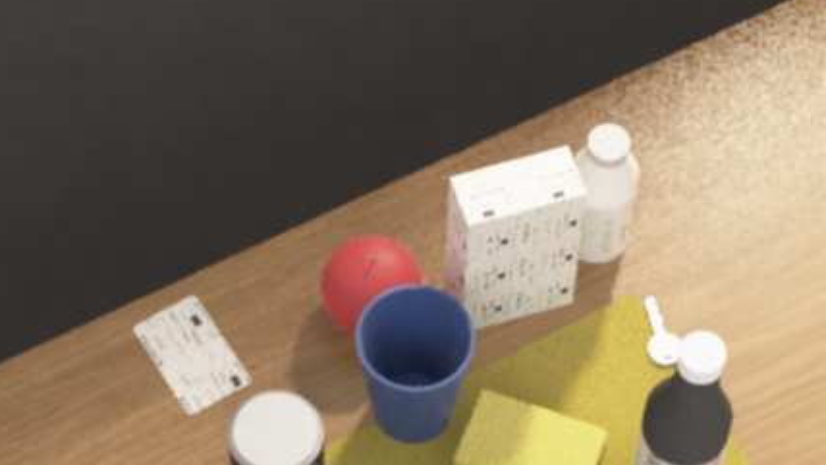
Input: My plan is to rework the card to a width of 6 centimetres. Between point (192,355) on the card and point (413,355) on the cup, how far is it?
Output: 17 centimetres
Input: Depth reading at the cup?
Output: 211 centimetres
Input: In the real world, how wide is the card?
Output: 5 centimetres
